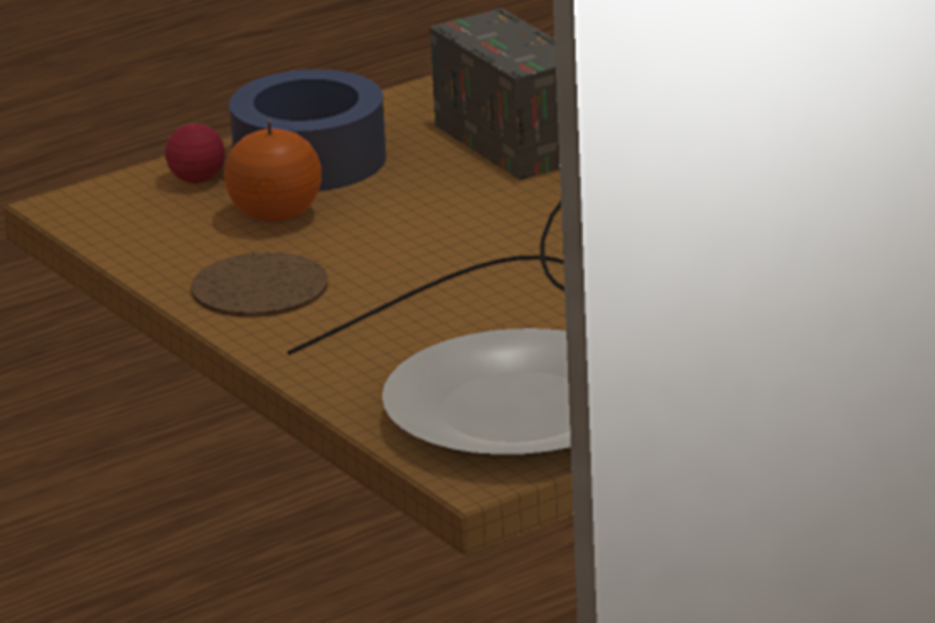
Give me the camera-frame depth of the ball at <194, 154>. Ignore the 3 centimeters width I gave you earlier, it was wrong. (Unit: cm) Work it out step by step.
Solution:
Real size ≈ 4.2 cm
Opposite edges: (165, 153), (224, 153)
Size in pixels = 224 - 165 = 59 px
Focal length ≈ 4120 px
Depth = focal length * real size / size in pixels = 4120 * 4.2 / 59 = 293.3 cm
